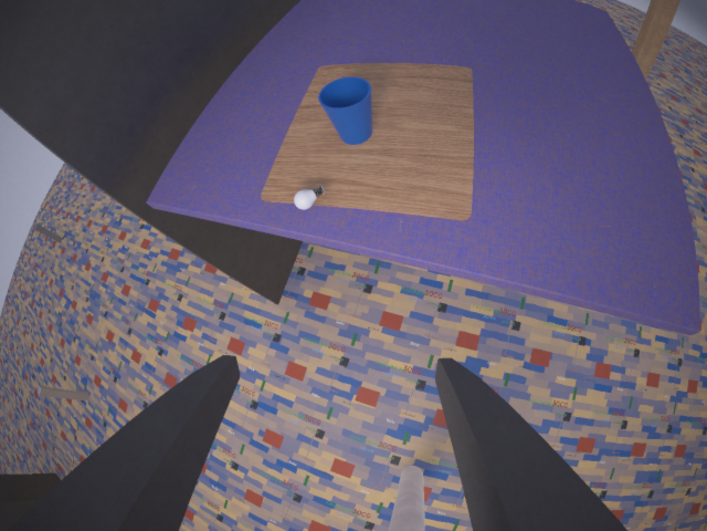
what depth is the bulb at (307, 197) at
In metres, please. 0.418 metres.
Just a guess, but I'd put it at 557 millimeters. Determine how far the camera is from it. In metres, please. 0.418 metres.
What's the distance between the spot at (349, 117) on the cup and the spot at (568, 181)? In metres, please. 0.331 metres.
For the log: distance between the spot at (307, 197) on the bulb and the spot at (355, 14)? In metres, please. 0.618 metres.
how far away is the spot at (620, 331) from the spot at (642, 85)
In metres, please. 1.094 metres.
